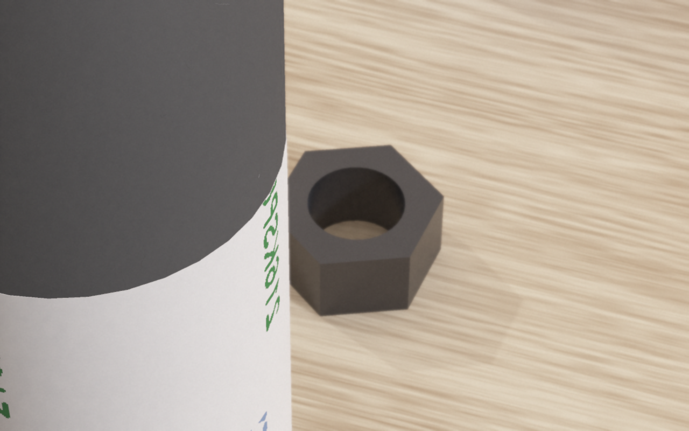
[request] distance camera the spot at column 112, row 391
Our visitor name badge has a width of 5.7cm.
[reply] ~39.3cm
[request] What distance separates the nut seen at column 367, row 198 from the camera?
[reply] ~58cm
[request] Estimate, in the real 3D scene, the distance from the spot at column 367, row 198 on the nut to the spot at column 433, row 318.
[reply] ~3.7cm
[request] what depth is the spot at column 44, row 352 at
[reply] ~38.4cm
